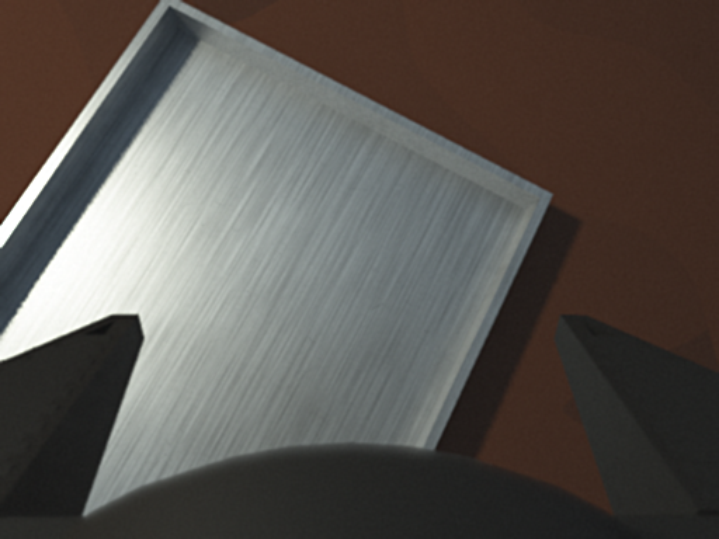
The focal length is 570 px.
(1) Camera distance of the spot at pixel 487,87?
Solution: around 0.226 metres
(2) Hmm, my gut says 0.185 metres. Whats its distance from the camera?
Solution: around 0.226 metres
